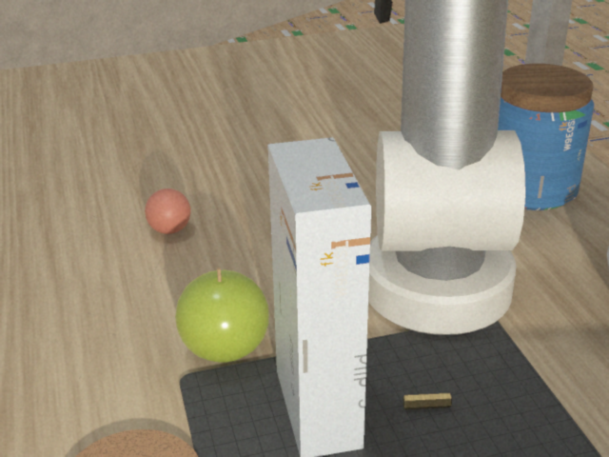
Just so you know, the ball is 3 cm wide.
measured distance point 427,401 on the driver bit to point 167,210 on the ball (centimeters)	22.7
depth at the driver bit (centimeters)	43.6
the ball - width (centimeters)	3
